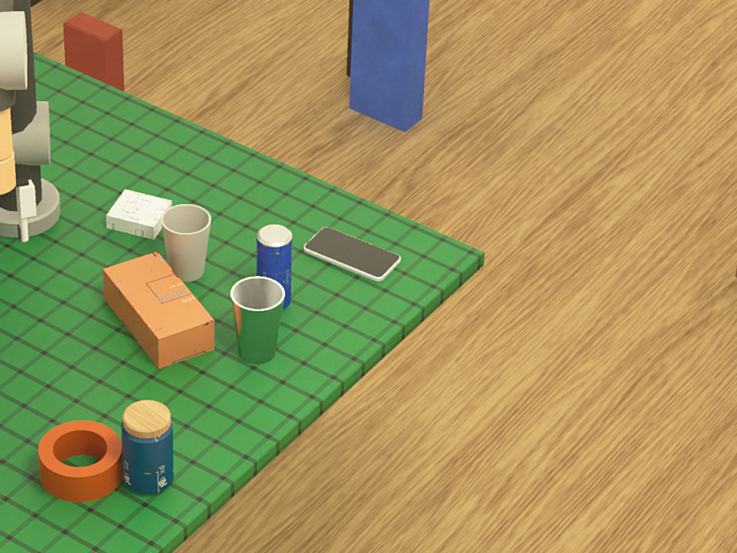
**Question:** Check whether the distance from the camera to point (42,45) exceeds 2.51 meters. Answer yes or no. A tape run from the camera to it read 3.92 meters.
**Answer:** Yes.

